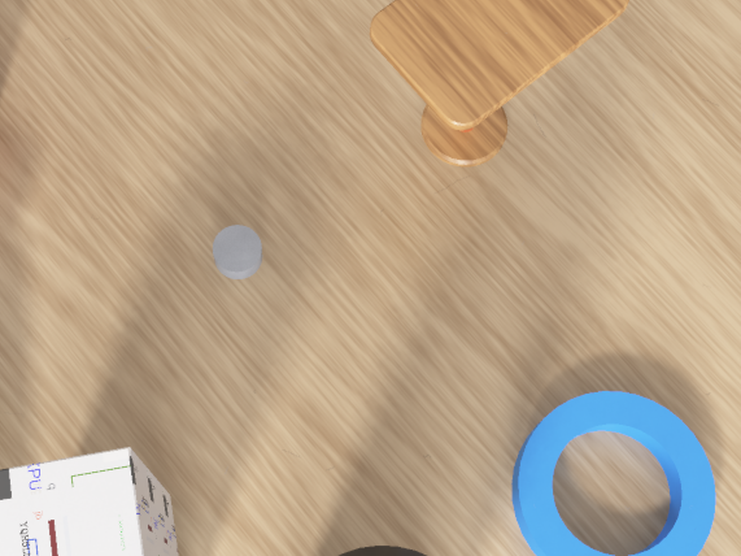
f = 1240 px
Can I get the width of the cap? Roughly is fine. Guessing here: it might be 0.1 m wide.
I'd put it at 0.03 m.
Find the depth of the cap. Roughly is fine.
I'd estimate 0.77 m.
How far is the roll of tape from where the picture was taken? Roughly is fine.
The roll of tape sits about 0.74 m away.
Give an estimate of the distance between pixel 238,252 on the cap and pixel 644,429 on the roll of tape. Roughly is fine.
Close to 0.27 m.
